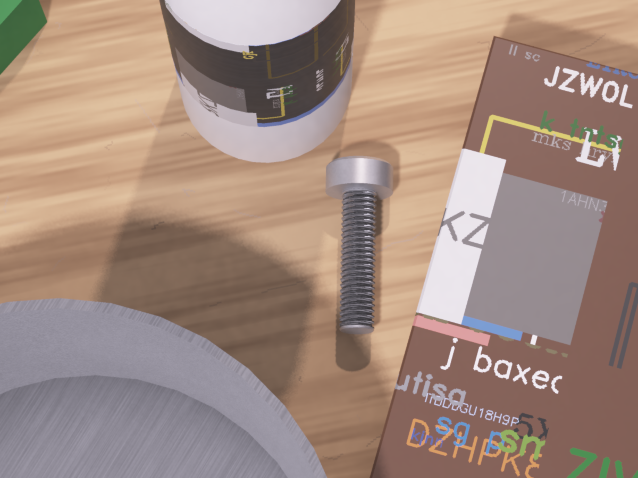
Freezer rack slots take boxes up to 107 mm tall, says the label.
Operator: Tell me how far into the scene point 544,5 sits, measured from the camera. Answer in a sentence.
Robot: Point 544,5 is at a depth of 669 mm.
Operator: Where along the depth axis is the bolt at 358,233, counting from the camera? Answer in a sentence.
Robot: Relative to the camera, the bolt at 358,233 sits at a depth of 631 mm.
